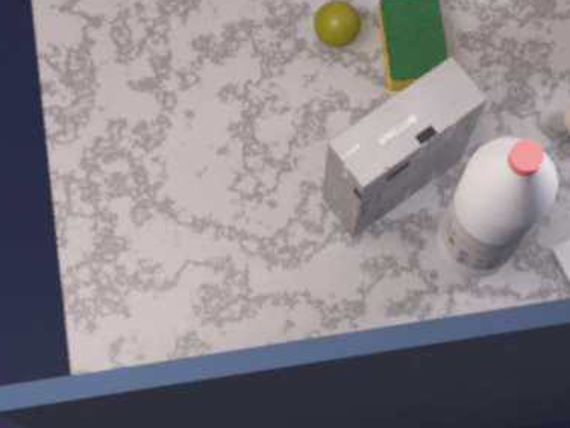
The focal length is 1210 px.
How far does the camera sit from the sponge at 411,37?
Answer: 141cm.
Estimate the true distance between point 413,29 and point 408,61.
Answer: 4cm.
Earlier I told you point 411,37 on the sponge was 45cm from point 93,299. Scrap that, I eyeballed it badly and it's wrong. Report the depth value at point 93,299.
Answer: 137cm.
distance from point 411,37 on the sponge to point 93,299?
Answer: 48cm.
